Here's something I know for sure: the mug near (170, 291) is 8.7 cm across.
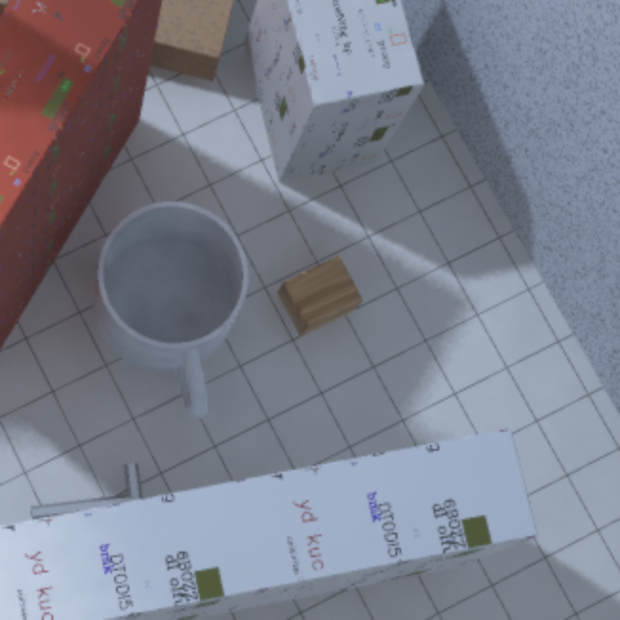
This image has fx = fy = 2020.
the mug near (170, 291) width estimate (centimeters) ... 8.7
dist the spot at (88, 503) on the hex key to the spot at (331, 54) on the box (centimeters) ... 30.9
